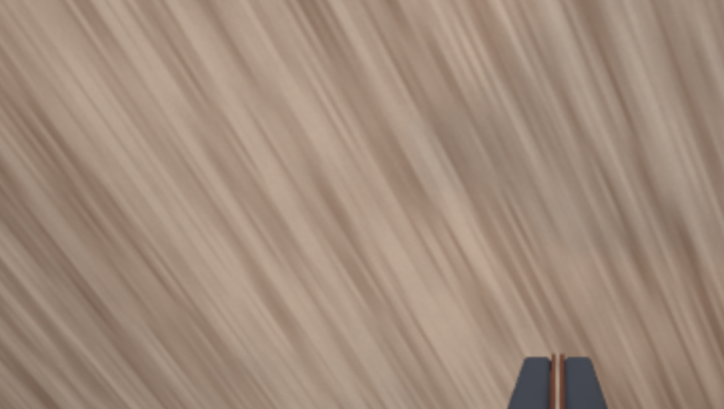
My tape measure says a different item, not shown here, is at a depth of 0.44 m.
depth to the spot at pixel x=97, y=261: 0.18 m
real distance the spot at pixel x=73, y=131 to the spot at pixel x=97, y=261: 0.03 m
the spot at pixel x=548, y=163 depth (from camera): 0.14 m
